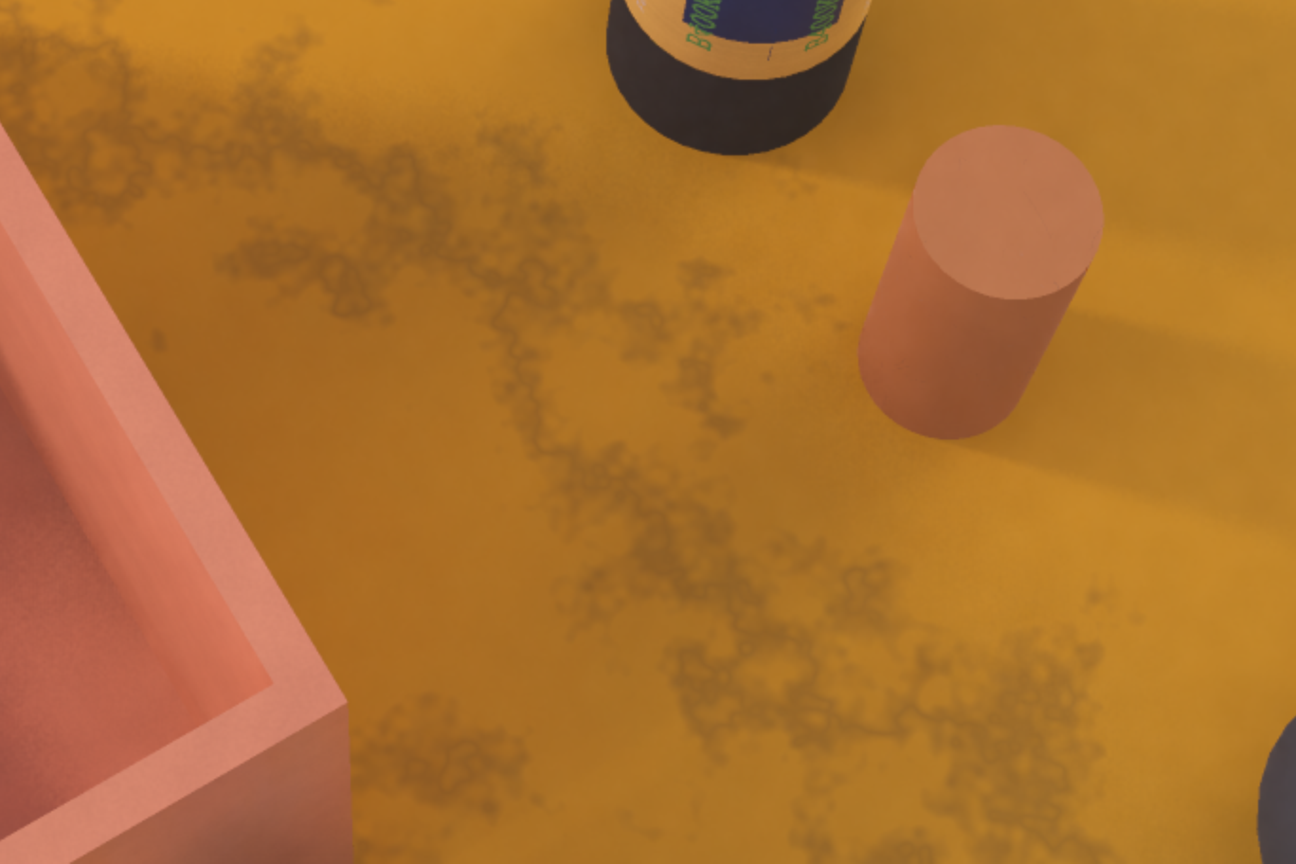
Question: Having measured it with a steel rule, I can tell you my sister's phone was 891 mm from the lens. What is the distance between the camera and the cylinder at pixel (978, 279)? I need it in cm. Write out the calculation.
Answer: Physical size ~ 3.8 cm
Opposite edges: (890, 250), (1061, 314)
Size in pixels = sqrt((1061 - 890)**2 + (314 - 250)**2) = 183 px
Focal length ~ 3090 px
Depth = focal length * physical size / size in pixels = 3090 * 3.8 / 183 = 64.2 cm
